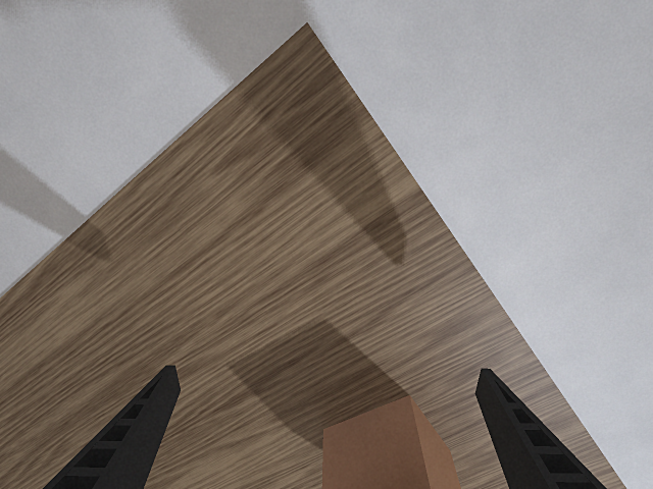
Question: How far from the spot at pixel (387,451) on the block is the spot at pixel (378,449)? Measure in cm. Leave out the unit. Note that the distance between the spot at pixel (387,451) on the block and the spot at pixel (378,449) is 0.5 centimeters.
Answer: 0.5

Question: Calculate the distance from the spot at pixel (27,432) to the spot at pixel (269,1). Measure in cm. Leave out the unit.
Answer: 24.4

